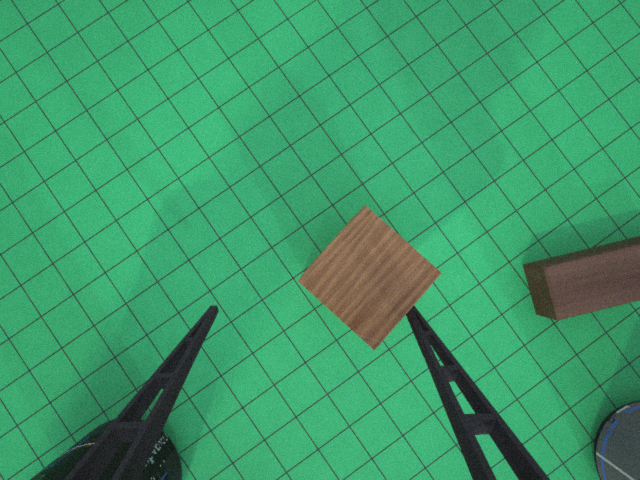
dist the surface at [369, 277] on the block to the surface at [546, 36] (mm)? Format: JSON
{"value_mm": 206}
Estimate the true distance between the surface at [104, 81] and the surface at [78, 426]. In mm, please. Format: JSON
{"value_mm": 217}
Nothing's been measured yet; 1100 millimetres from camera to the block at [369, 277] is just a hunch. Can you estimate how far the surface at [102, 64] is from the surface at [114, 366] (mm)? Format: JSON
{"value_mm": 193}
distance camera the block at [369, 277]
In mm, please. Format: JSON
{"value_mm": 116}
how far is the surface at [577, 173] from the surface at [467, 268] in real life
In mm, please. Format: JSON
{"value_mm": 95}
